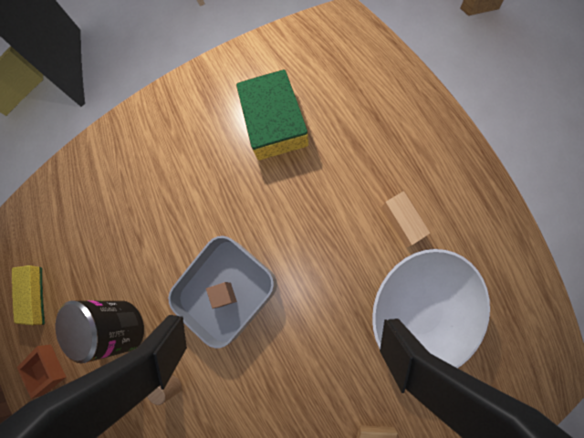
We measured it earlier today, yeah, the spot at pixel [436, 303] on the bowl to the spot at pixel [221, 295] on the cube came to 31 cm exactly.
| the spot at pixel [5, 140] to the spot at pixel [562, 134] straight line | 392.8 cm |
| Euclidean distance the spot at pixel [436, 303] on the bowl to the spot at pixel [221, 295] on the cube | 31 cm |
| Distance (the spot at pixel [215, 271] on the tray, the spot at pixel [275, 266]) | 9 cm |
